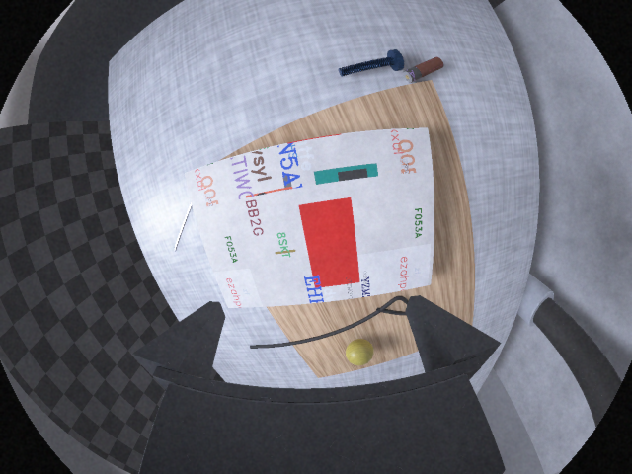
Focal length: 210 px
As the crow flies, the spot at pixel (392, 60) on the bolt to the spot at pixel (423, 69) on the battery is 1.3 inches.
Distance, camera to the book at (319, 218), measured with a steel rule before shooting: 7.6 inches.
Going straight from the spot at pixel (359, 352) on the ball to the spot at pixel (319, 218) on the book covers 7.2 inches.
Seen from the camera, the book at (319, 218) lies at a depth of 7.6 inches.
